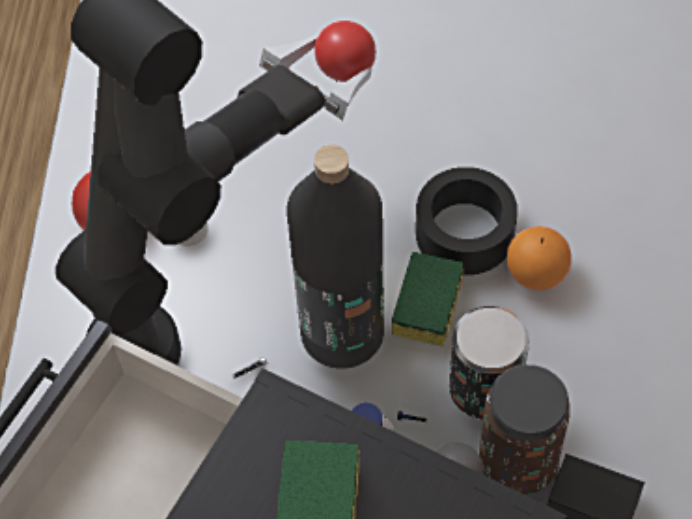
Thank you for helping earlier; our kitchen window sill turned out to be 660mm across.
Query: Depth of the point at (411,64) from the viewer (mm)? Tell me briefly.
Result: About 1711mm.
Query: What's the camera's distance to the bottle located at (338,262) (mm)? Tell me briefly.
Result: 1325mm.
